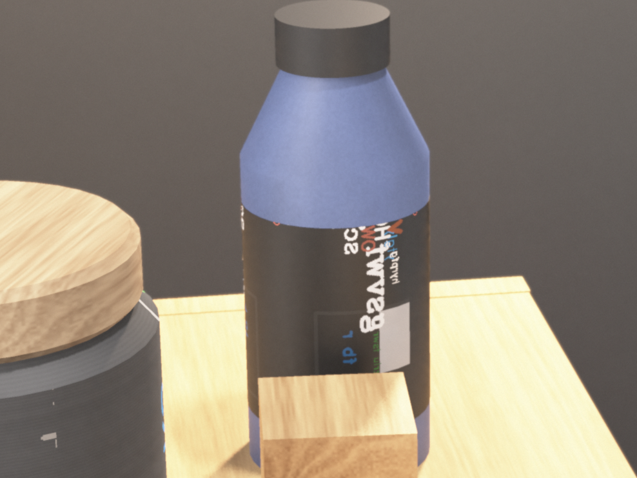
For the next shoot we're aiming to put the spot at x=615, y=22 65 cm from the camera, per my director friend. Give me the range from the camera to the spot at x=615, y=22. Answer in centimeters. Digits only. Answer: 105.9
